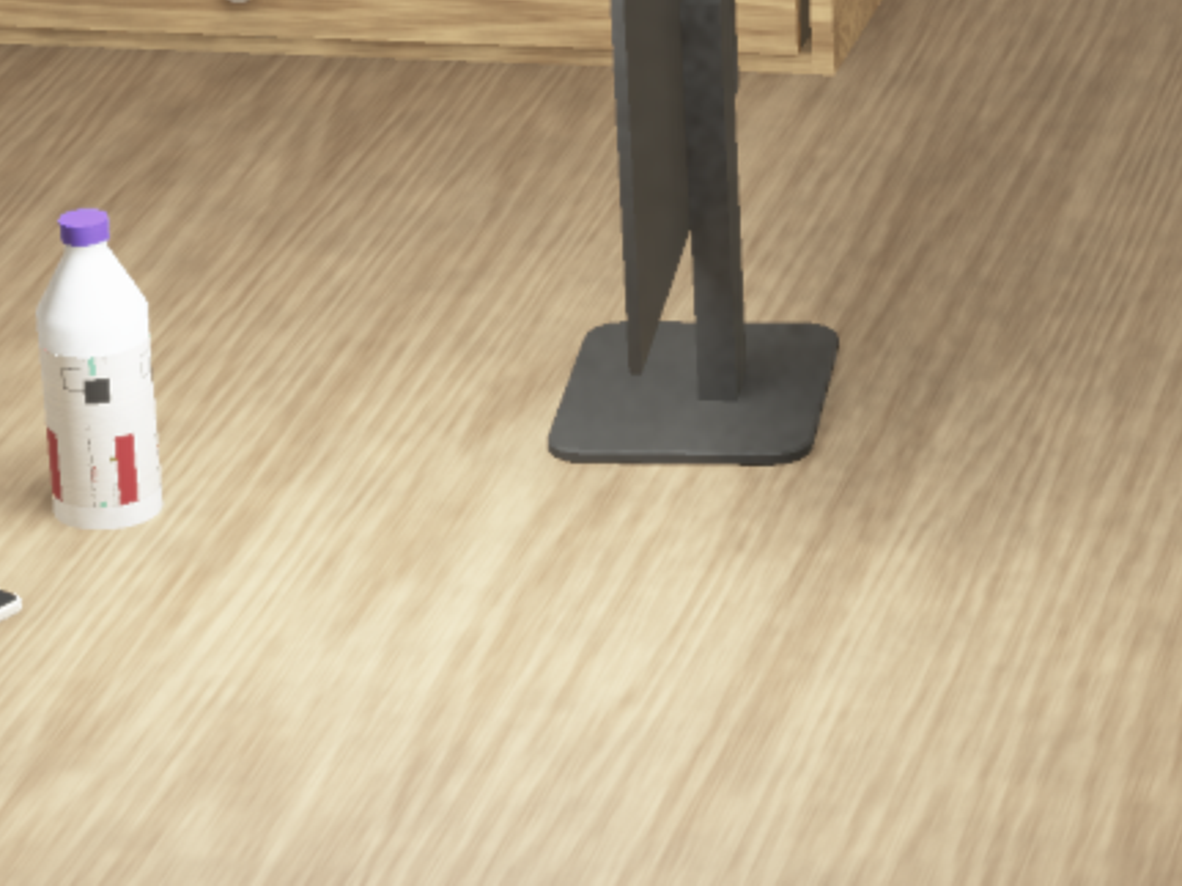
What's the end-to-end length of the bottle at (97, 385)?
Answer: about 0.7ft
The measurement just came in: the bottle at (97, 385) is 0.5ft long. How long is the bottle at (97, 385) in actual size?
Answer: 0.5ft
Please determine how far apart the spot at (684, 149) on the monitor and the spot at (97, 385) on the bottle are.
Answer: about 1ft
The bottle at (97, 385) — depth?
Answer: about 8.9ft
